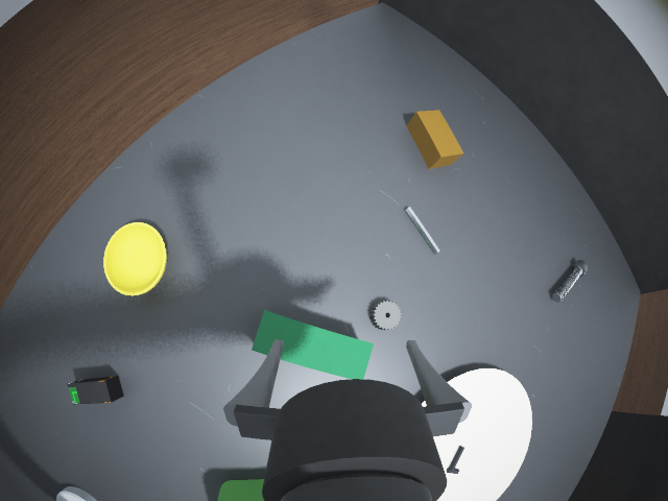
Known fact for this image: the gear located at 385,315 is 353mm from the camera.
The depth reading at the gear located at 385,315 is 353mm.
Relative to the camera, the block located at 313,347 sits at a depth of 276mm.
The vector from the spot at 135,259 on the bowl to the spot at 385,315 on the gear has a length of 320mm.
